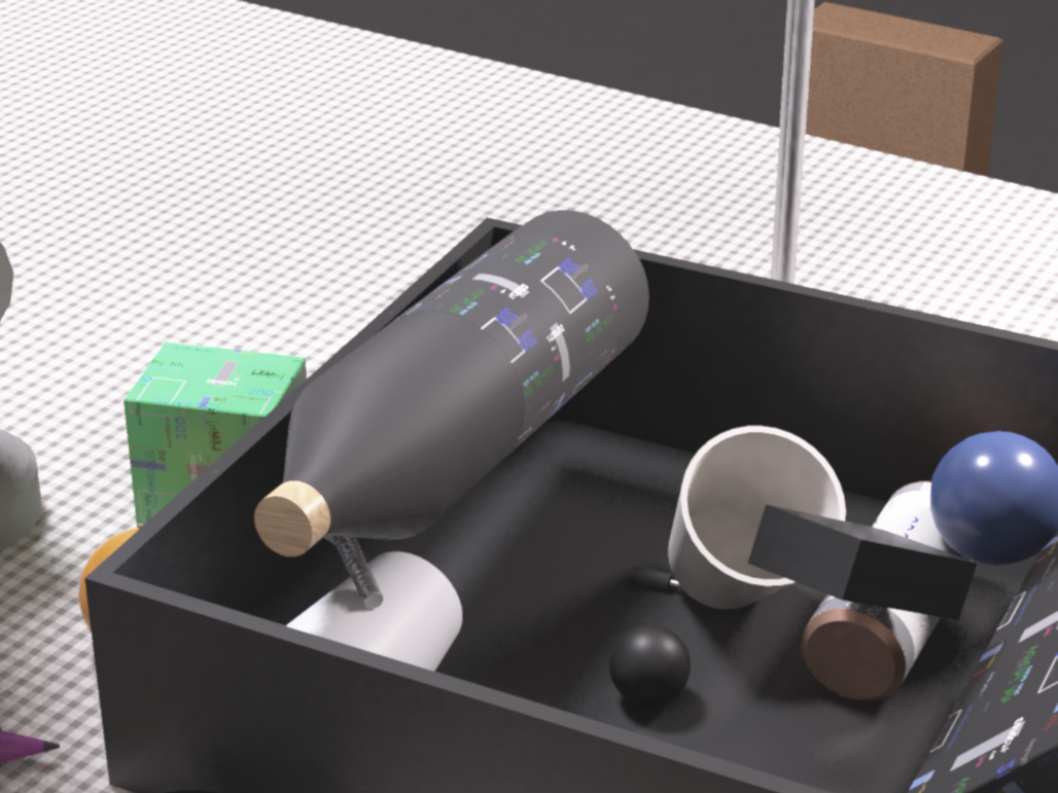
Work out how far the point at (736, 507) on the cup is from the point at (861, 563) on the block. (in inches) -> 7.7 in
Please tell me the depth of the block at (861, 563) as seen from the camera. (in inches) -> 41.6 in
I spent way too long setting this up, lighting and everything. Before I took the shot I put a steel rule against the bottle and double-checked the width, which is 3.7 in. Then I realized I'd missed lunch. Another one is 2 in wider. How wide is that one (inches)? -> 5.7 in
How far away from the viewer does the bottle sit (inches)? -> 48.3 in
